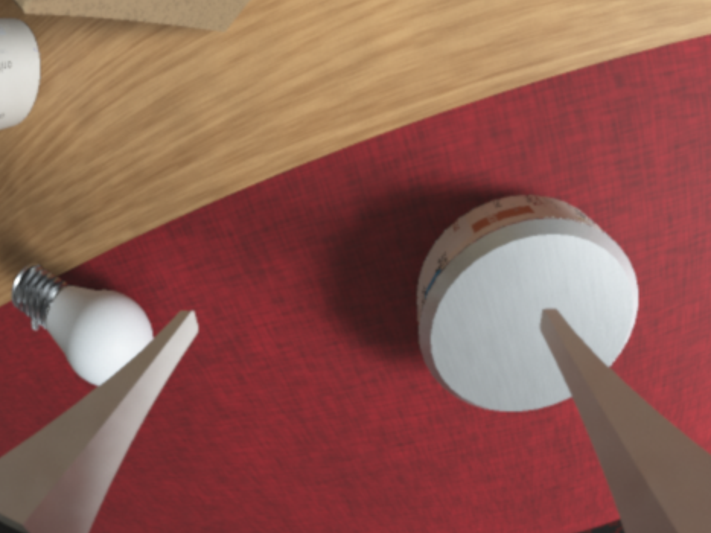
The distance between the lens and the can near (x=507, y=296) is 139 millimetres.
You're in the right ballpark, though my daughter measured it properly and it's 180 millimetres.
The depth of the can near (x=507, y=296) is 180 millimetres.
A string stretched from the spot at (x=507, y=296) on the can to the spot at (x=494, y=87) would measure 96 millimetres.
